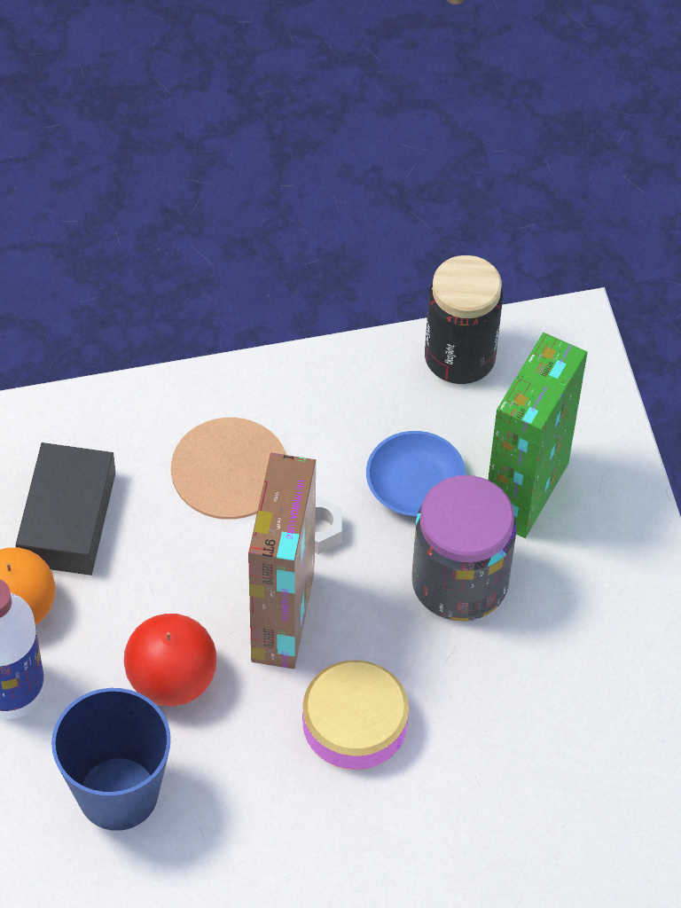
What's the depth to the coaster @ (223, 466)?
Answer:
about 226 centimetres
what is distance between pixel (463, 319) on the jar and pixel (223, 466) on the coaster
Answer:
about 24 centimetres
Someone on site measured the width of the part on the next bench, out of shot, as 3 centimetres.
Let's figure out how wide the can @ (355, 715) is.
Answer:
about 8 centimetres
